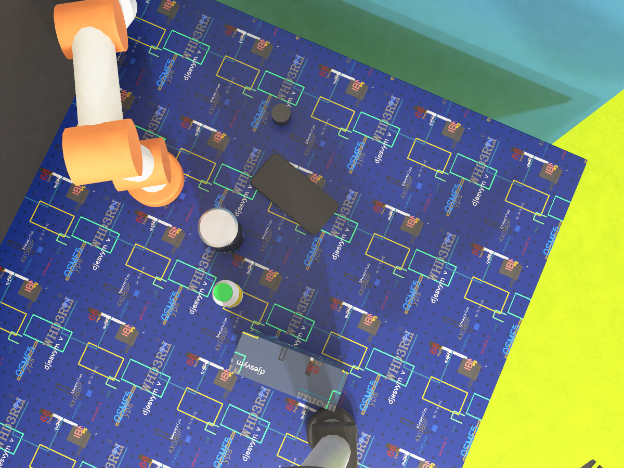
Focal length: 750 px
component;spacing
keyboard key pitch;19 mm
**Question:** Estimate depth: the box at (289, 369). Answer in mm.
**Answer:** 1104 mm

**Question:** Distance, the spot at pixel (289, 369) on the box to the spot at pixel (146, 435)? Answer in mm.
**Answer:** 351 mm

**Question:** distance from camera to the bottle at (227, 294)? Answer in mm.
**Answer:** 1211 mm

